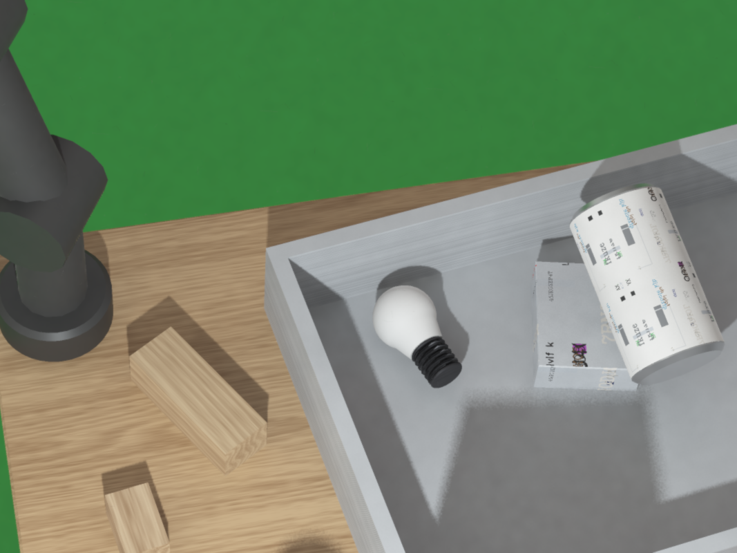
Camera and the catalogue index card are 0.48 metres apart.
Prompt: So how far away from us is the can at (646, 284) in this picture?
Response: 1.54 metres

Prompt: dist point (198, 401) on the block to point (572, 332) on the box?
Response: 0.26 metres

